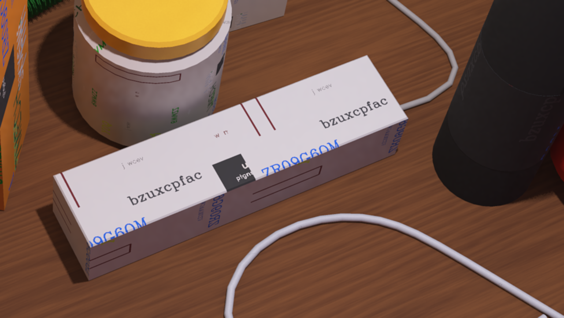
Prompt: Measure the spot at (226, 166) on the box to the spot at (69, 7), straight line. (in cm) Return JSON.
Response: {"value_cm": 15.9}

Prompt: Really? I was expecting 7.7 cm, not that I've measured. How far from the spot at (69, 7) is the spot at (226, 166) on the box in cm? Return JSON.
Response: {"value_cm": 15.9}

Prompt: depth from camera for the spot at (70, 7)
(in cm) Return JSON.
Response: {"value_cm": 88.8}

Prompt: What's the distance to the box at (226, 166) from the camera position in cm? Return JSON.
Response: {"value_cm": 80}

